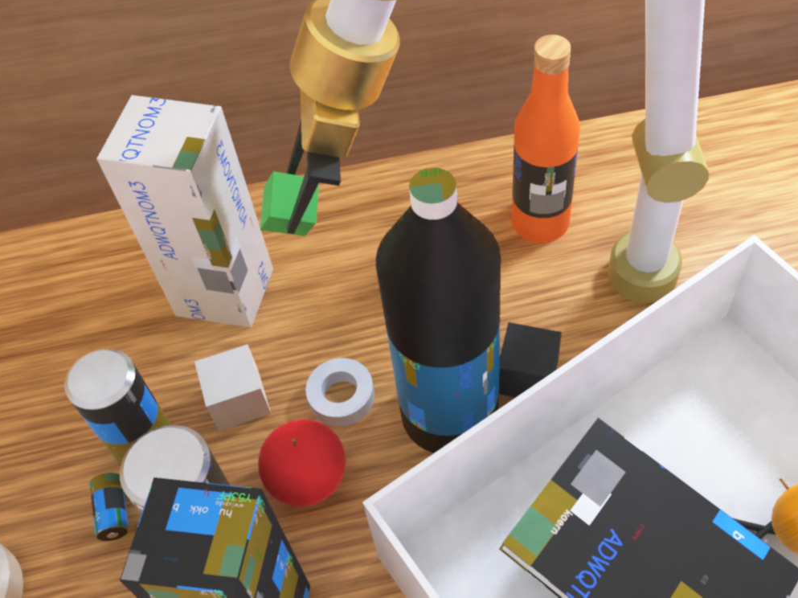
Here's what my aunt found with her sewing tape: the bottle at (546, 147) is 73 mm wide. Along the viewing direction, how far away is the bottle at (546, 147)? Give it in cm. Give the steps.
Physical size ≈ 7.3 cm (from the question)
Edge pixels: (514, 137), (578, 140)
Apparent size = √((578 − 514)² + (140 − 137)²) = 64 px
Focal length ≈ 950 px
Depth = focal length × physical size ÷ apparent size = 950 × 7.3 ÷ 64 = 108.4 cm
